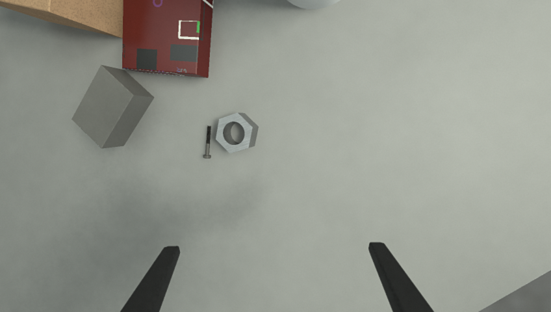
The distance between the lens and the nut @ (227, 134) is 25.2 cm.
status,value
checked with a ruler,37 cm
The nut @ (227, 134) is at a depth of 37 cm.
